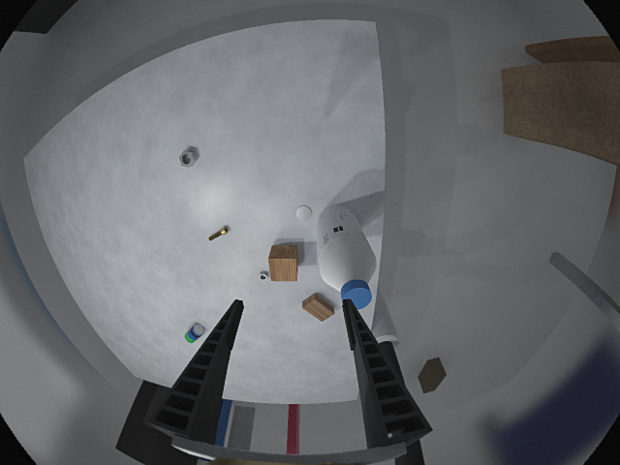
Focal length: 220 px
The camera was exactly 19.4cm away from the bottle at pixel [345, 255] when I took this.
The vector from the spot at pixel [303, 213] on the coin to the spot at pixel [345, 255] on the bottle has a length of 12.1cm.
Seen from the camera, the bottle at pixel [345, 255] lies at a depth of 19.4cm.
